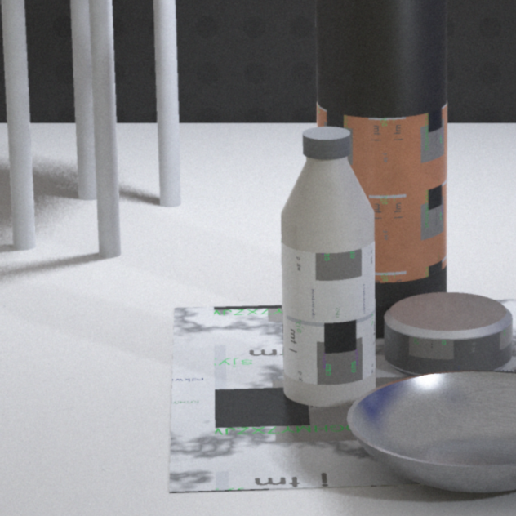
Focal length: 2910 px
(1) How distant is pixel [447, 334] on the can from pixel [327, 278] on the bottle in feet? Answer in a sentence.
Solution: I'd say 0.3 ft.
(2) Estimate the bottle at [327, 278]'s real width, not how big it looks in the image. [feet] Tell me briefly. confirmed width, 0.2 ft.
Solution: 0.2 ft wide.
